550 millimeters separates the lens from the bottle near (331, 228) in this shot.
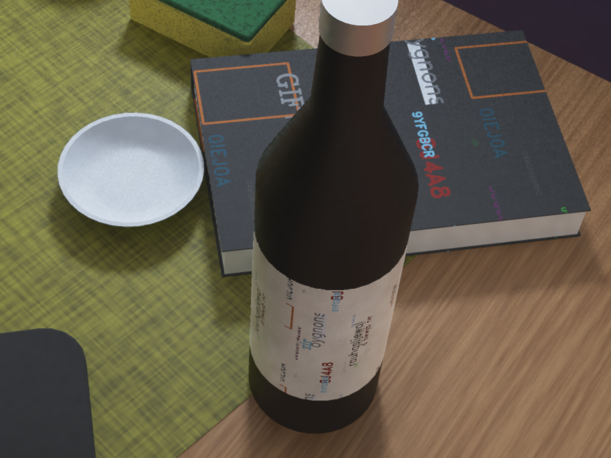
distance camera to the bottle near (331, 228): 550 millimeters.
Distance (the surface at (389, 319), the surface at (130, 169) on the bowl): 239 millimeters.
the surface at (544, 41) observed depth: 1096 millimeters.
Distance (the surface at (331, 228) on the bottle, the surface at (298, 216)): 16 millimeters.
